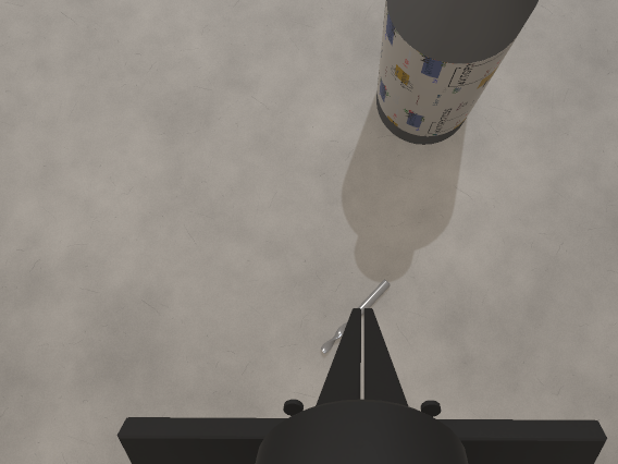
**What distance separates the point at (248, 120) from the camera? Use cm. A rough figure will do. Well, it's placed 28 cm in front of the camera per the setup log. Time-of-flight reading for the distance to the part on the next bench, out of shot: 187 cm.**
28 cm.

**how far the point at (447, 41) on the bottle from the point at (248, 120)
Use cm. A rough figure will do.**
16 cm.

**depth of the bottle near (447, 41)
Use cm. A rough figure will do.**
16 cm.

